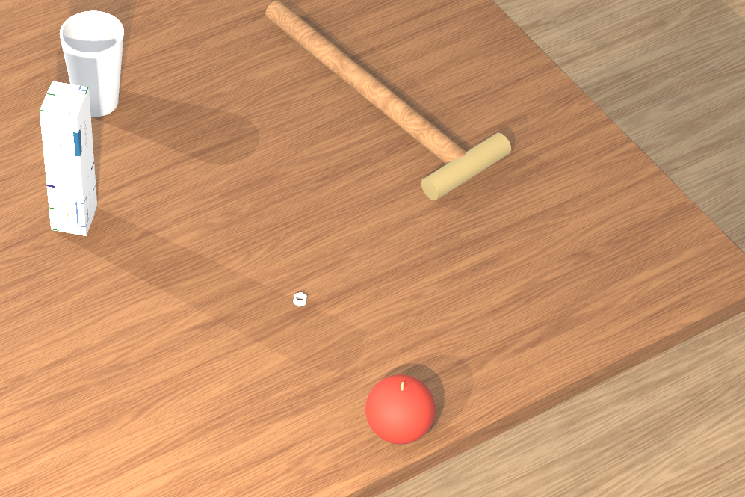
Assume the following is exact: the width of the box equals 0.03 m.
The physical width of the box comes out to 0.03 m.
